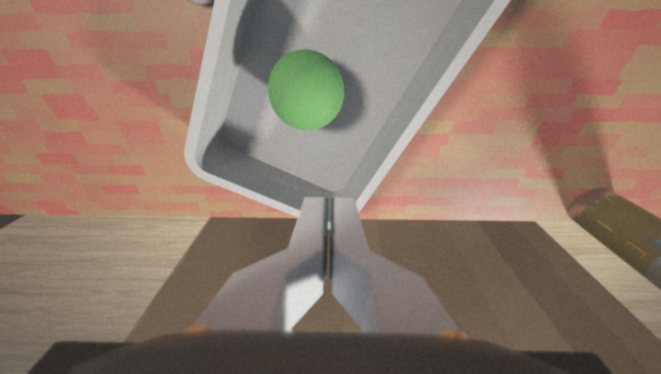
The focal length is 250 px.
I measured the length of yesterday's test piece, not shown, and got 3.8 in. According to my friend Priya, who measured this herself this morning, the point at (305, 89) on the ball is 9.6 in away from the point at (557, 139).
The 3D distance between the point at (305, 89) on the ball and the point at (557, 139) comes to 9.6 in.
